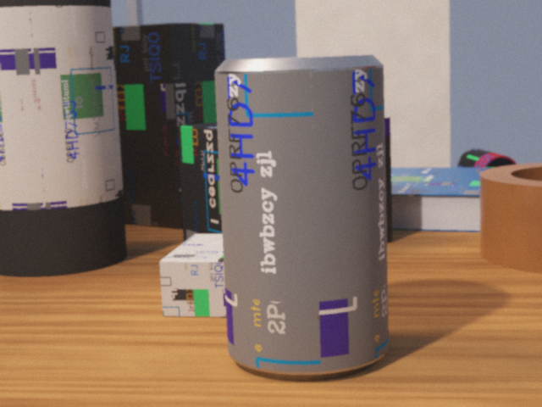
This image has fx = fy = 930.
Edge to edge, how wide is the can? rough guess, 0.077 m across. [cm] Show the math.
Distance from the camera ≈ 36.0 cm
Edge pixels: (222, 222), (385, 216)
Span in the image = √((385 - 222)² + (222 - 216)²) = 163 px
Actual span = distance from the camera × span in the image / focal length = 36.0 × 163 / 930 = 6.3 cm
